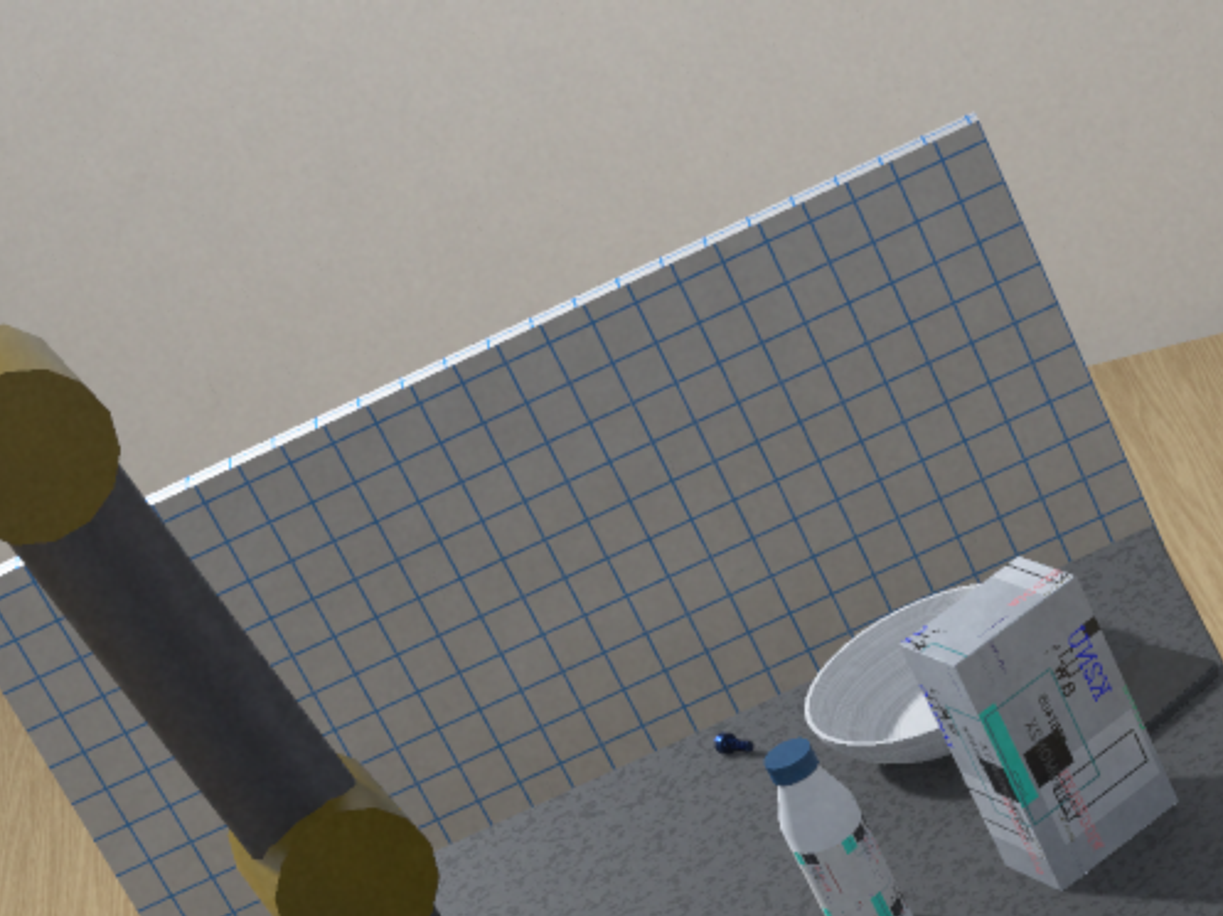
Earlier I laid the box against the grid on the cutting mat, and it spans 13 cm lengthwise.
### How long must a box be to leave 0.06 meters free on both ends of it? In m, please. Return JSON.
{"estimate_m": 0.25}

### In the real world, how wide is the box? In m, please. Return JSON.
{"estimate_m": 0.08}

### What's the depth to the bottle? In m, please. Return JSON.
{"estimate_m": 1.7}

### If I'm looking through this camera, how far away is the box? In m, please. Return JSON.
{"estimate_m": 1.68}

